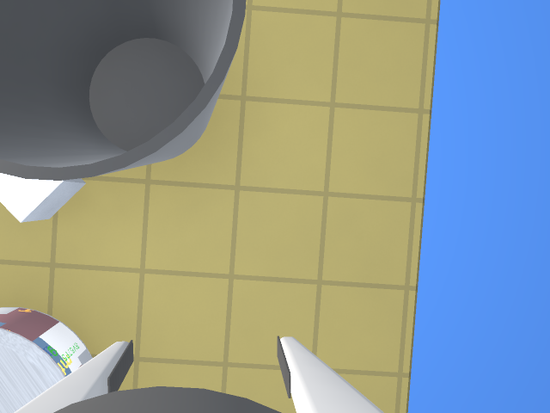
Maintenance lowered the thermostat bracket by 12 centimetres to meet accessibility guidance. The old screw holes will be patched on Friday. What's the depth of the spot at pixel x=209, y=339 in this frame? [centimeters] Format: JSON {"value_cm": 18.7}
